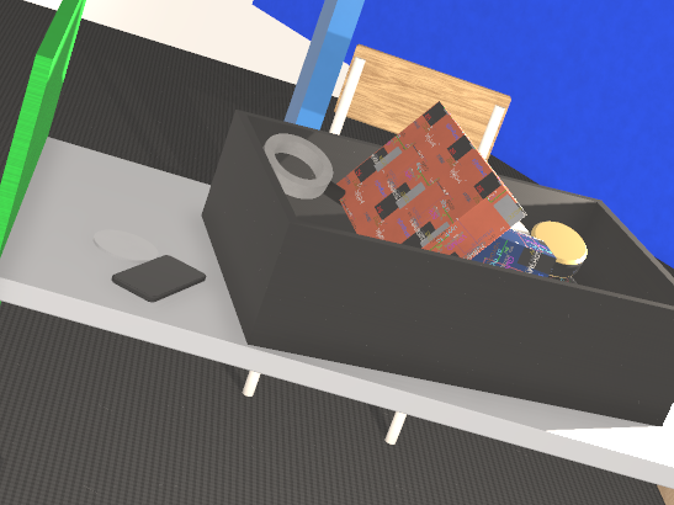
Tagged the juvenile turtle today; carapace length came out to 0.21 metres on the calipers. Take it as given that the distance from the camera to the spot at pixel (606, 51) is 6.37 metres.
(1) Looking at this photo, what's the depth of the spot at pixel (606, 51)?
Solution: 6.37 metres
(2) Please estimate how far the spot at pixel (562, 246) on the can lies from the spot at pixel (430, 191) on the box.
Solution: 0.25 metres
